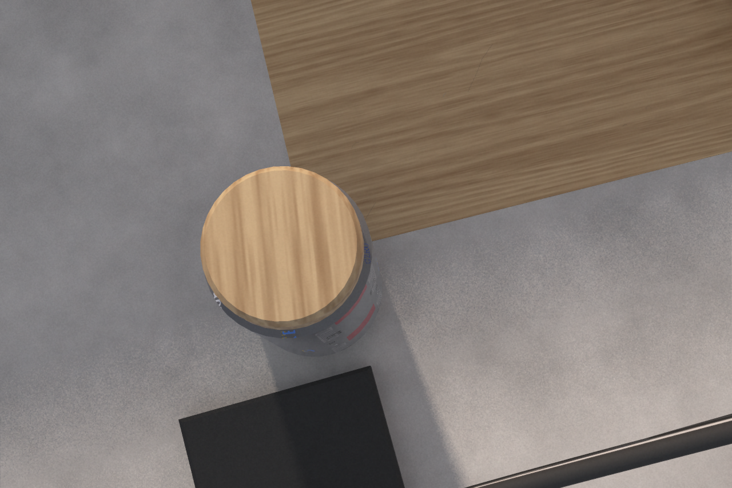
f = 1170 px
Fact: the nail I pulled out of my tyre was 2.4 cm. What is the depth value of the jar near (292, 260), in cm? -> about 43 cm
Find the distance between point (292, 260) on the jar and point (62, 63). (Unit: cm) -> about 23 cm
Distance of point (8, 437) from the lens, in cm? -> about 56 cm
